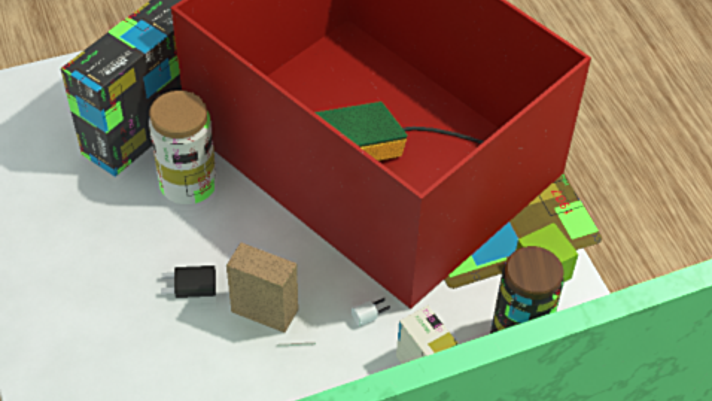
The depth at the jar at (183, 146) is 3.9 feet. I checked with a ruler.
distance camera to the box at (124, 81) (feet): 3.9
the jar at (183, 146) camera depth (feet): 3.9
